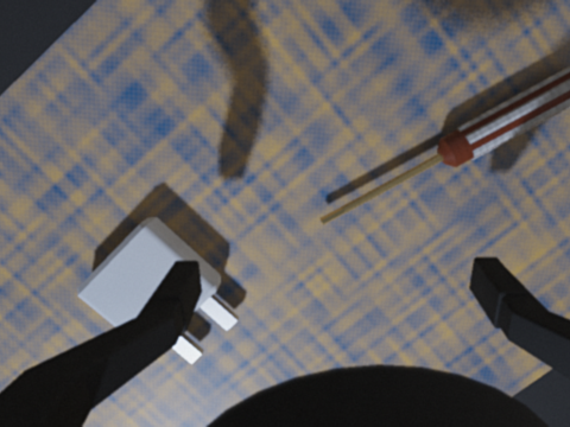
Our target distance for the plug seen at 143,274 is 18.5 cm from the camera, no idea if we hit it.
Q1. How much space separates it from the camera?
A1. Roughly 17.3 cm.

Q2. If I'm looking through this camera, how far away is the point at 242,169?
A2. It's about 17.6 cm away.

